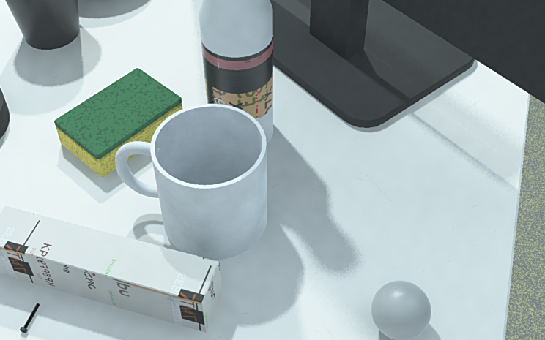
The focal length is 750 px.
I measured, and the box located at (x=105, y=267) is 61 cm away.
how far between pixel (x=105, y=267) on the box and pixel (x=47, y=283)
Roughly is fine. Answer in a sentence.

Taking depth into account, pixel (x=105, y=267) on the box and pixel (x=47, y=283) are 7 cm apart.

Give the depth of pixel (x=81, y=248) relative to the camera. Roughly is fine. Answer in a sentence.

The distance between the lens and pixel (x=81, y=248) is 62 cm.

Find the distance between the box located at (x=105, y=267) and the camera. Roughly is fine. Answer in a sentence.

The box located at (x=105, y=267) has a depth from the camera of 61 cm.

